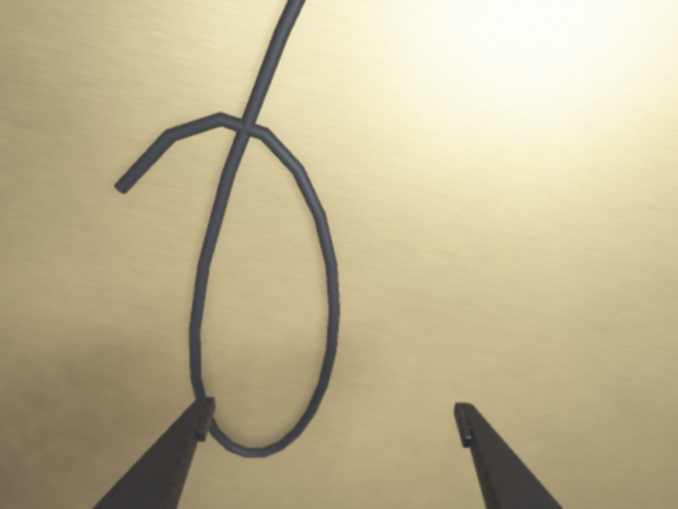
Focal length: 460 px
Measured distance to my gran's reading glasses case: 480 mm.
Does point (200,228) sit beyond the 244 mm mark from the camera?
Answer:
No
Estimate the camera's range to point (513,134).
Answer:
Approximately 188 mm
